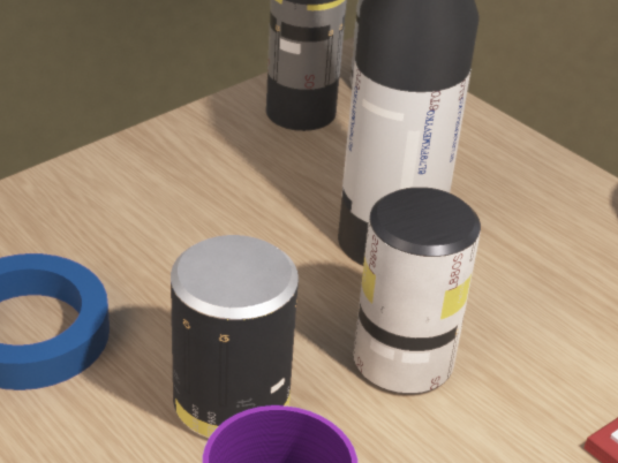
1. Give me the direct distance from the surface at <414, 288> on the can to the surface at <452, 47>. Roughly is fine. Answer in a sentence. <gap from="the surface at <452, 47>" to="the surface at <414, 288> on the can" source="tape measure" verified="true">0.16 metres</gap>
It comes to 0.16 metres.
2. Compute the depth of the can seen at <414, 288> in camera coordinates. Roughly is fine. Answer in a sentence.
It's 0.72 metres away.
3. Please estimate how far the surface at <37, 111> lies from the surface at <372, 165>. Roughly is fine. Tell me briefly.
Straight line: 1.57 metres.
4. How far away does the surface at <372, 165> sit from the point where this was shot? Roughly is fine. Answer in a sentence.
The camera is 0.83 metres from the surface at <372, 165>.
